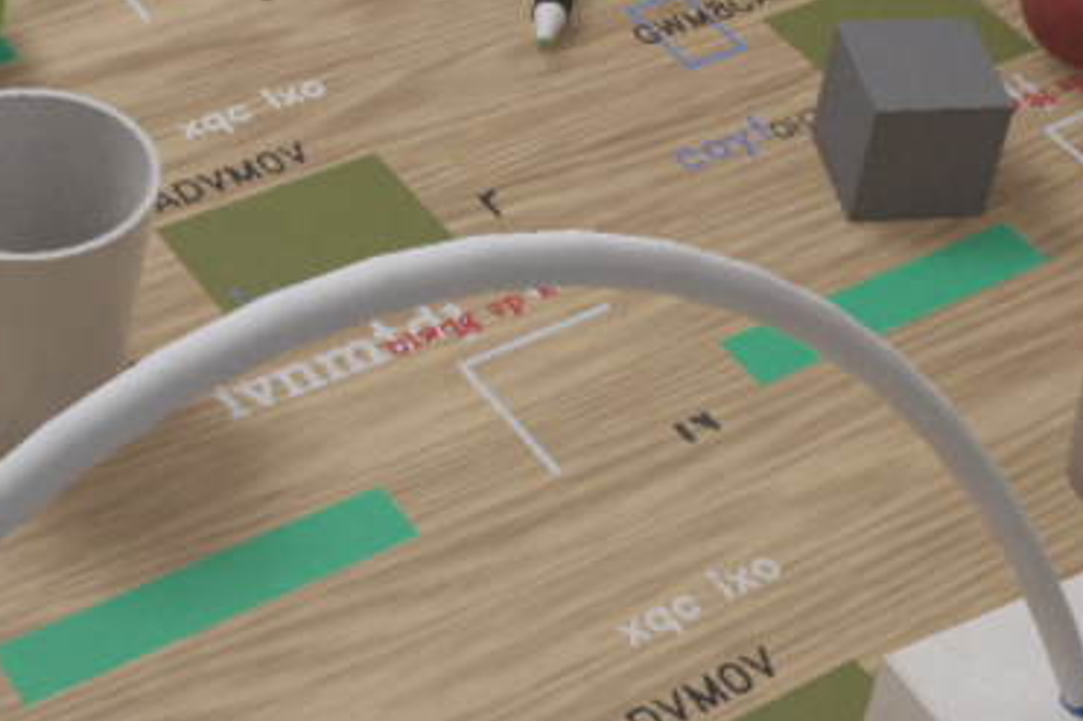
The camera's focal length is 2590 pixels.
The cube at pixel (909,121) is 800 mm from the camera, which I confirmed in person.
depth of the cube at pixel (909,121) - 800 mm
